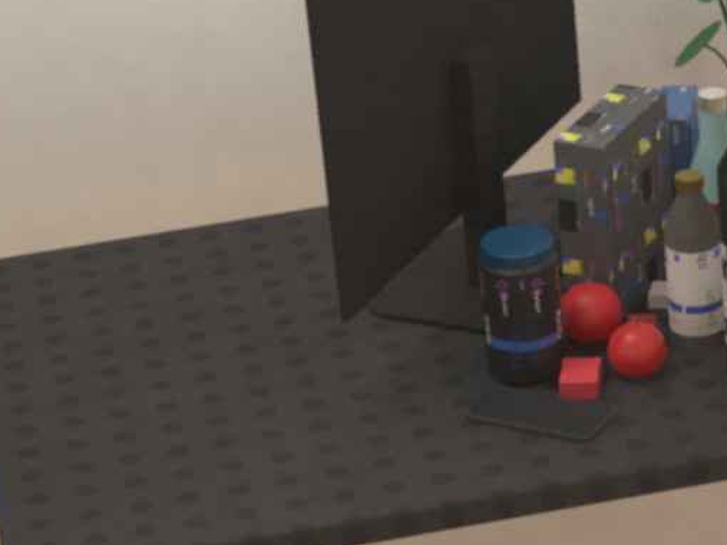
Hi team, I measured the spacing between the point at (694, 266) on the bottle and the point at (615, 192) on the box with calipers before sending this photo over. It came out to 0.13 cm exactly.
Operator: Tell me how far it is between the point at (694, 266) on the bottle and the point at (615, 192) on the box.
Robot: Roughly 0.13 metres. The 0.13 cm figure must have the wrong number or unit.
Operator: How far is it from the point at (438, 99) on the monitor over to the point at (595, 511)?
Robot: ~0.93 metres
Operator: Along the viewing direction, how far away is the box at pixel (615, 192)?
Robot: Its depth is about 3.44 metres.
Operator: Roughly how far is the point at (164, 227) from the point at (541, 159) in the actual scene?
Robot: Around 0.47 metres.
